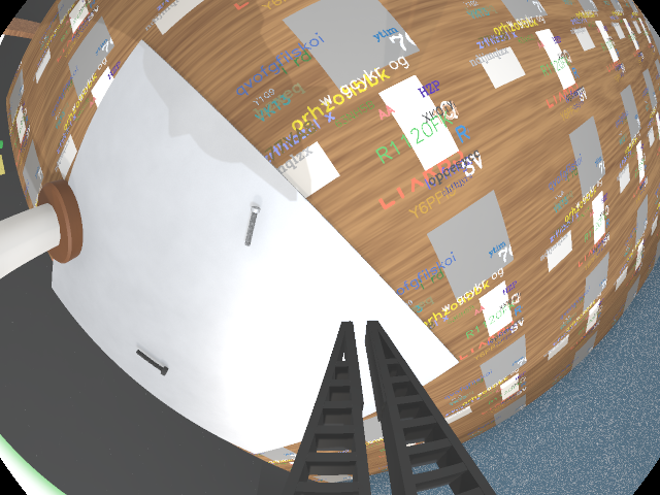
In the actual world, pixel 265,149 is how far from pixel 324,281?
9.8 cm
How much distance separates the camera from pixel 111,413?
25.8 cm
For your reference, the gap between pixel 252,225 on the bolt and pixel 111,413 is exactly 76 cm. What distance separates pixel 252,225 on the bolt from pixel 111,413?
76 cm
